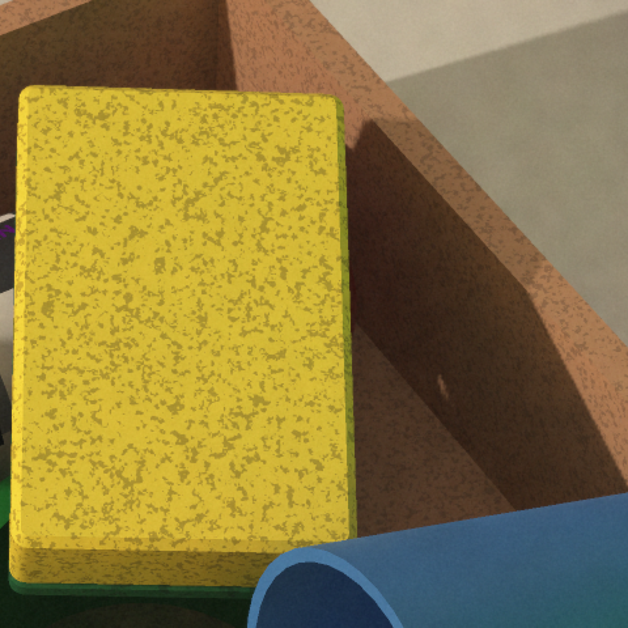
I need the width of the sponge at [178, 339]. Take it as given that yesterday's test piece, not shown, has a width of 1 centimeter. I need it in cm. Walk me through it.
Distance from the camera ≈ 73.7 cm
Opposite edges: (14, 339), (351, 346)
Apparent size = √((351 - 14)² + (346 - 339)²) = 337 px
Focal length ≈ 3390 px
Physical size = distance from the camera × apparent size / focal length = 73.7 × 337 / 3390 = 7.3 cm
